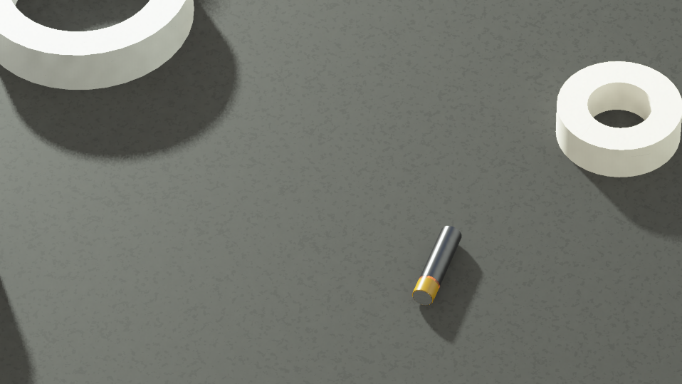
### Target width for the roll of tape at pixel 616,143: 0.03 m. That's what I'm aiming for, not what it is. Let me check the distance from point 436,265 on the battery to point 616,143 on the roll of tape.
0.11 m

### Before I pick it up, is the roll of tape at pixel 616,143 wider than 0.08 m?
nope

